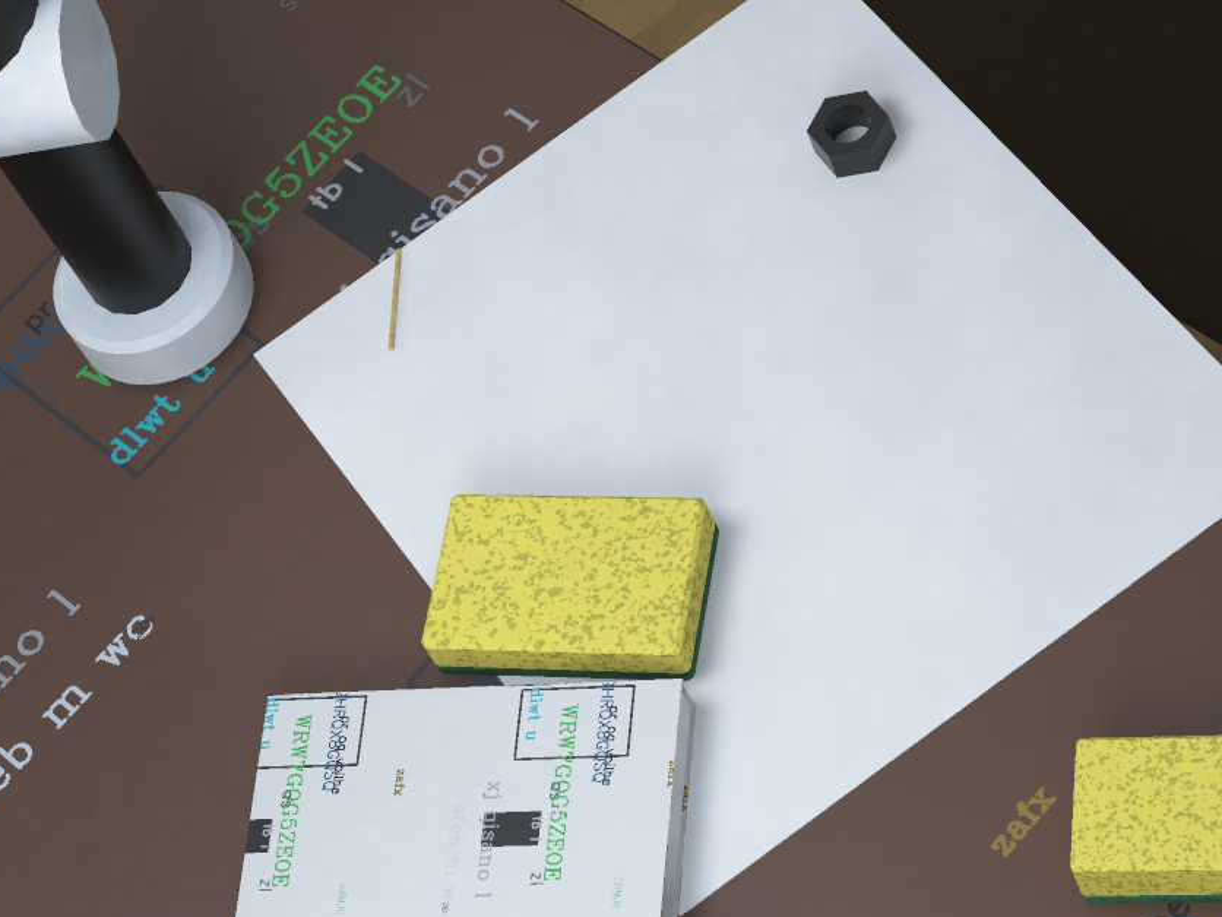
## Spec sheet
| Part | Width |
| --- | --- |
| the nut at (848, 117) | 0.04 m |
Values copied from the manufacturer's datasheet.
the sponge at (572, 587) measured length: 0.13 m.
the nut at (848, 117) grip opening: 0.04 m.
